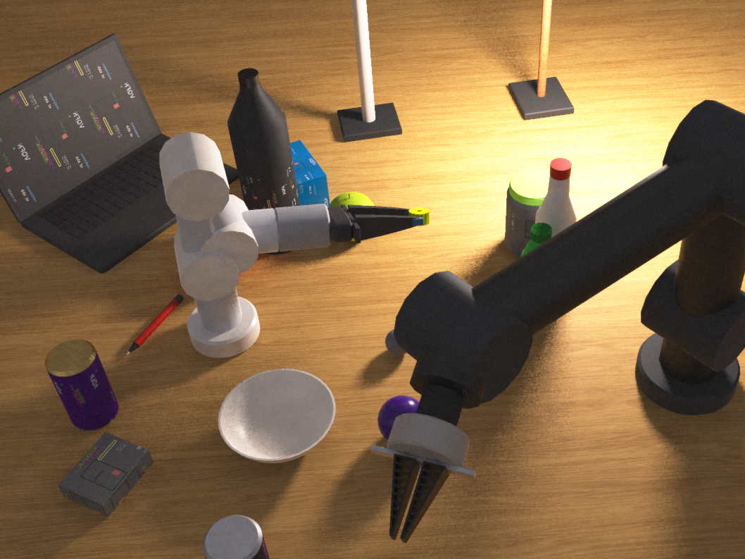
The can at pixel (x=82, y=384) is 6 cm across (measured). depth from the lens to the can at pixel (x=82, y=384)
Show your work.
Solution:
Physical size: about 6.0 cm (your figure)
Edge pixels: (59, 396), (105, 373)
Size in pixels = sqrt((105 - 59)^2 + (396 - 373)^2) = 51 px
Focal length: about 930 px
Distance from the camera = focal length * physical size / size in pixels = 930 * 6.0 / 51 = 109.4 cm
